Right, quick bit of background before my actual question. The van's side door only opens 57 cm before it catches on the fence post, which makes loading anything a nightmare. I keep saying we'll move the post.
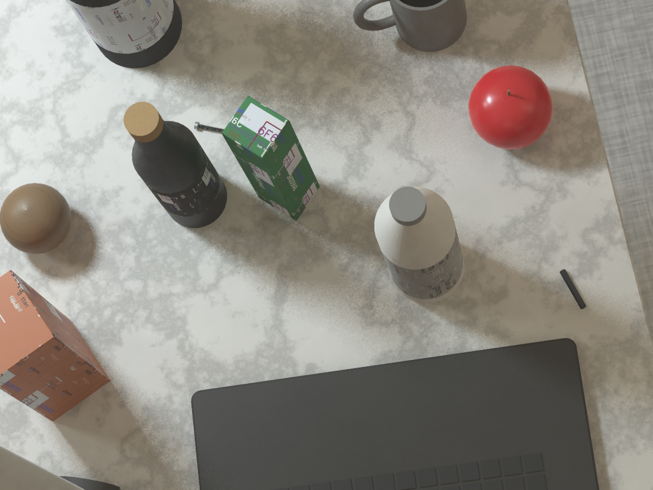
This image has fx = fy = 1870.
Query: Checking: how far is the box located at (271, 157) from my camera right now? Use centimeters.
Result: 159
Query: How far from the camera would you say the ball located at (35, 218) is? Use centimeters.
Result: 172
